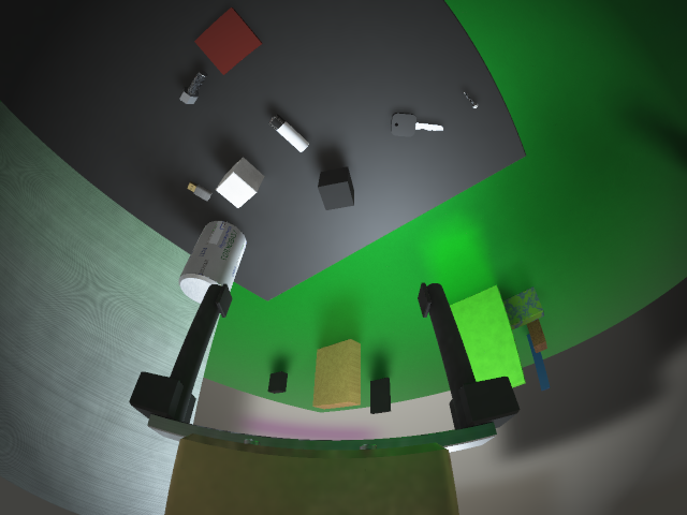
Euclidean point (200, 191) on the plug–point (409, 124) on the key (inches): 11.1
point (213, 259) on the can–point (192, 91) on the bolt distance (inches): 8.3
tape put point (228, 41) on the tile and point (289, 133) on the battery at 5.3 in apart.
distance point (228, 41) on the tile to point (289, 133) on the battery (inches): 5.3
